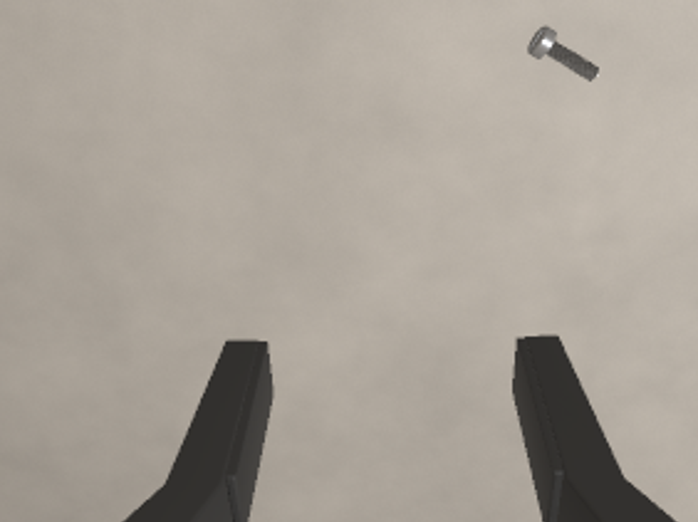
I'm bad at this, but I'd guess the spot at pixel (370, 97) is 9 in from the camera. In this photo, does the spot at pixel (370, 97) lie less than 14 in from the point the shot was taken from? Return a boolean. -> true
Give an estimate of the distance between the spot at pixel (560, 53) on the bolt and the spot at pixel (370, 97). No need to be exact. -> 3 in
